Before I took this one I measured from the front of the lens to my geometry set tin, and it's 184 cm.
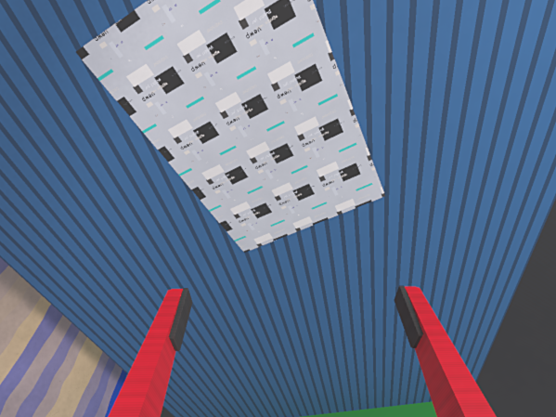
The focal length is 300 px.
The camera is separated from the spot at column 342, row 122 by 32.5 cm.
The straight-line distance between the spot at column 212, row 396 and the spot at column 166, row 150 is 64.6 cm.
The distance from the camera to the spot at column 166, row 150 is 34.1 cm.
